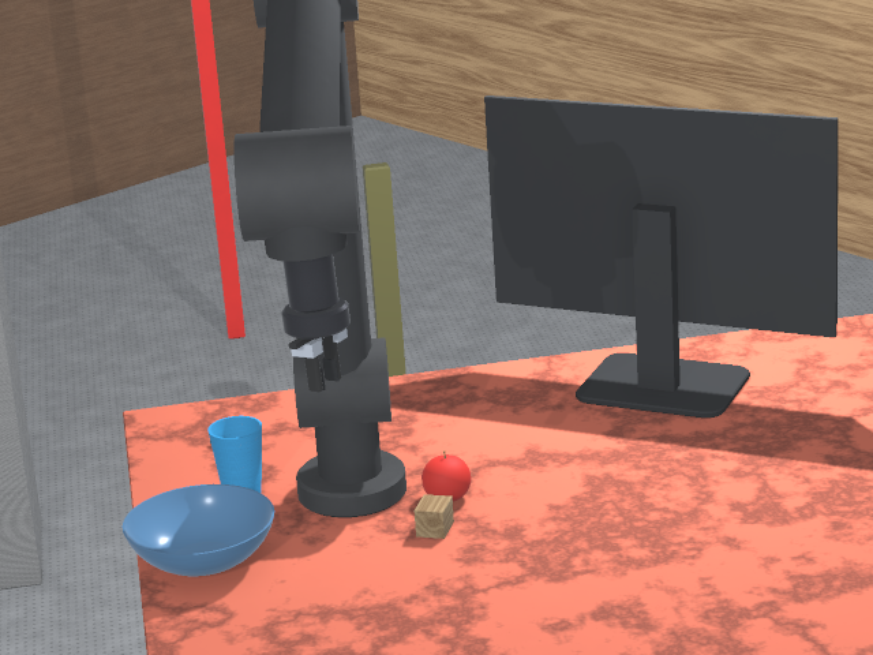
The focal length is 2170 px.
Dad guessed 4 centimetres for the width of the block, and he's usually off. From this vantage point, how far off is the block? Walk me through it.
Physical size ≈ 5.1 cm
Edges: (414, 515), (453, 517)
Size in the image = √((453 − 414)² + (517 − 515)²) = 39 px
Distance from the camera = focal length × physical size / size in the image = 2170 × 5.1 / 39 = 283.8 cm
